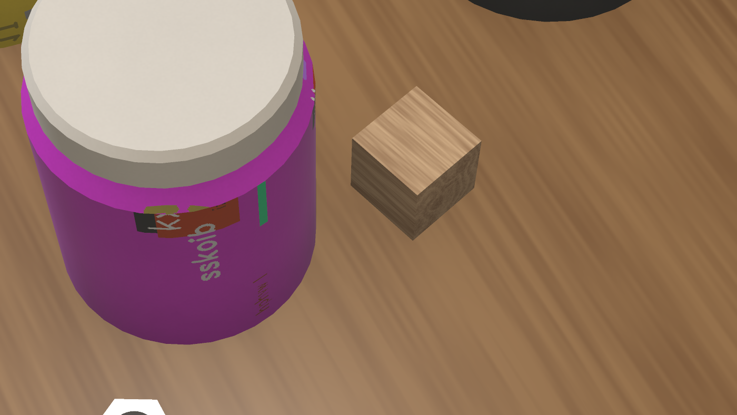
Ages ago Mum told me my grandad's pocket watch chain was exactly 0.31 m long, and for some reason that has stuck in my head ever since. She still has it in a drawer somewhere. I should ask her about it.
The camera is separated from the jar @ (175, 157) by 0.365 m.
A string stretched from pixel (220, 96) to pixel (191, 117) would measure 0.009 m.
